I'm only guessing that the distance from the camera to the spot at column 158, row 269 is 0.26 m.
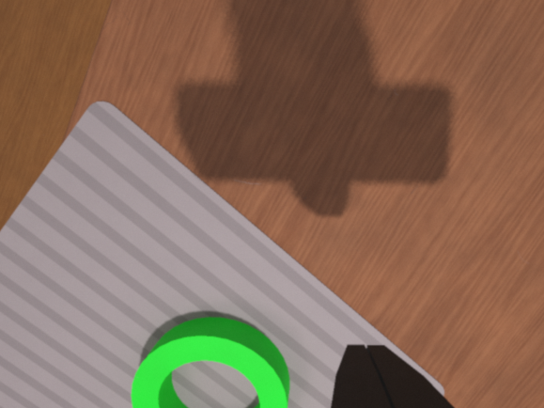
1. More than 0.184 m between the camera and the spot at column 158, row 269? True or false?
true
